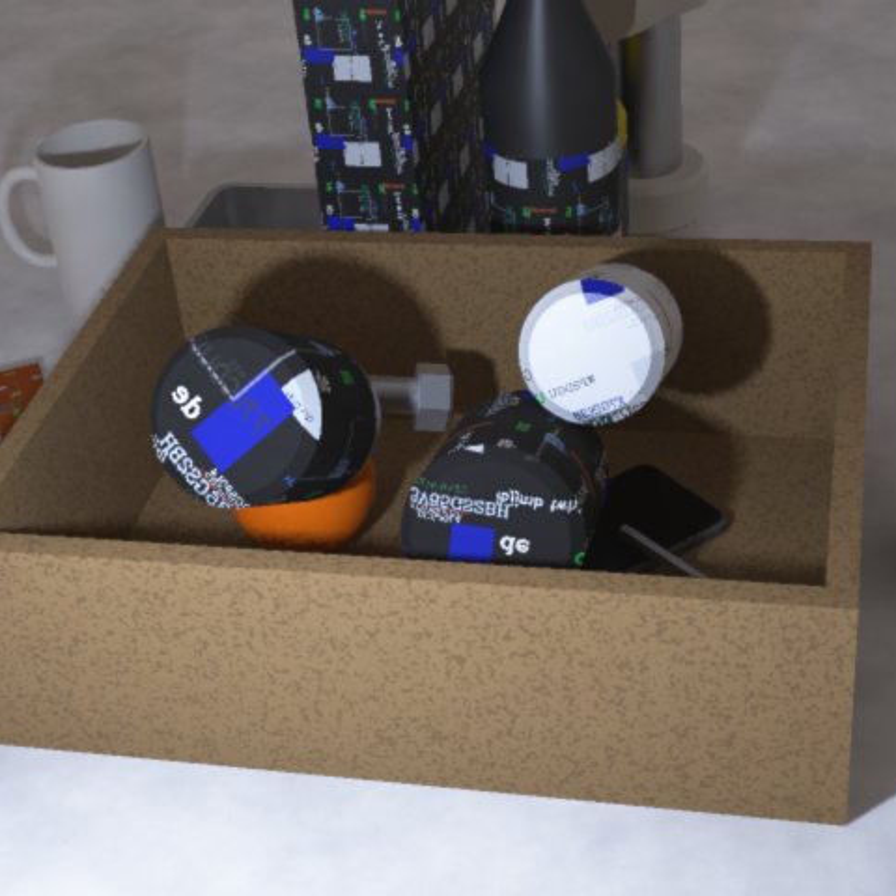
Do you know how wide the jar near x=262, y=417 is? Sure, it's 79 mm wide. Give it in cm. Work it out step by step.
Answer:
Physical span ≈ 7.9 cm (given)
There's nothing to calculate: the width is 7.9 cm.
